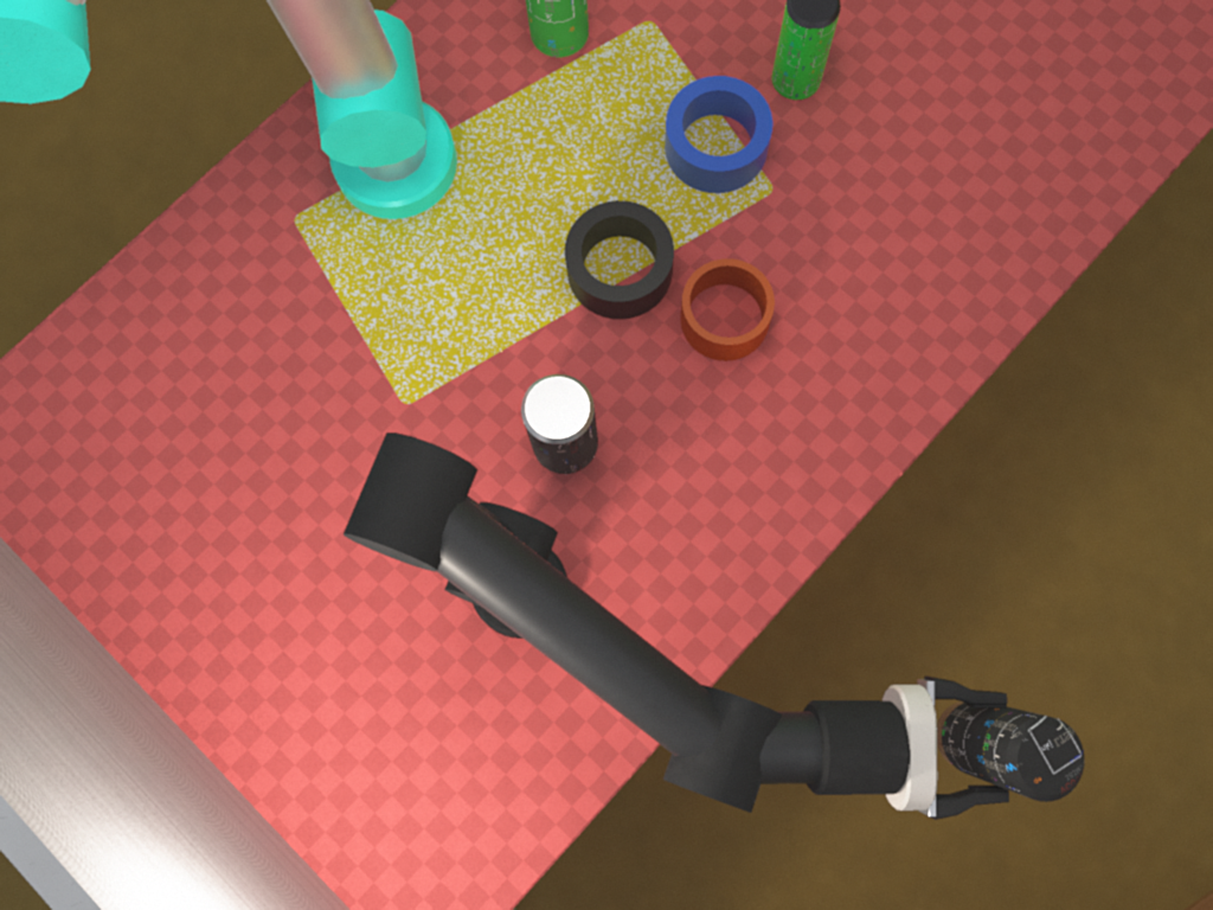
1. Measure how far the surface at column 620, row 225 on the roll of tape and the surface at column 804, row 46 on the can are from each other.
254 mm.
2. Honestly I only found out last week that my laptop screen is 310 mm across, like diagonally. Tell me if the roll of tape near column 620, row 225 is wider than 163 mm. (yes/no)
No.
